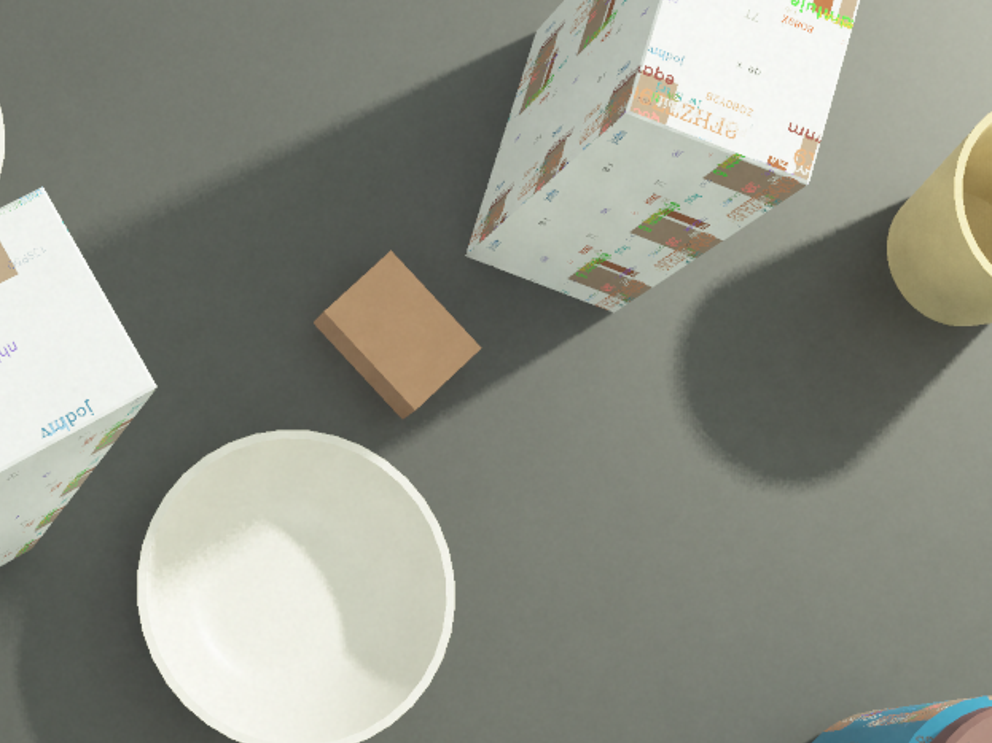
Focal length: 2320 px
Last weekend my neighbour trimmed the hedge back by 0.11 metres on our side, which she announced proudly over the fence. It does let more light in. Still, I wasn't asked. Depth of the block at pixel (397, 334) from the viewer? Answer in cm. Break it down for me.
Actual size ≈ 4.7 cm
Edge pixels: (352, 287), (442, 384)
Size in the image = √((442 - 352)² + (384 - 287)²) = 132 px
Distance = focal length · actual size / size in the image = 2320 · 4.7 / 132 = 82.6 cm
